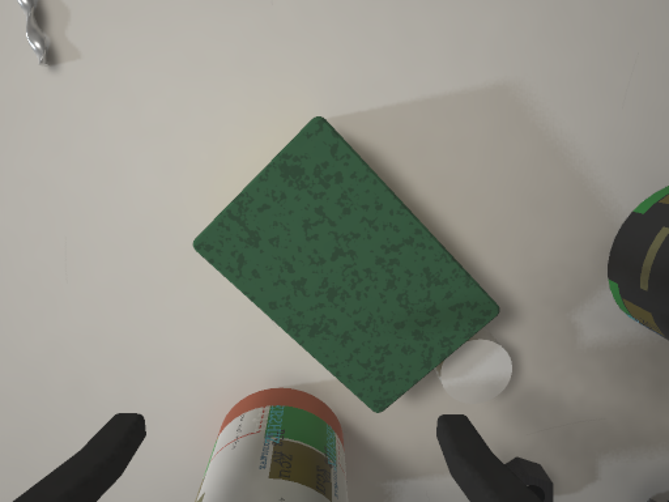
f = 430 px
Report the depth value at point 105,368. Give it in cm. Approximately 21.2cm.
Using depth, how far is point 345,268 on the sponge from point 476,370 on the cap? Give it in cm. Somewhere around 8.6cm.
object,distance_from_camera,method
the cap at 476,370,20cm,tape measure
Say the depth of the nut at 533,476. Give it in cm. That's 22.3cm.
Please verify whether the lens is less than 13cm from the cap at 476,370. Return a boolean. False
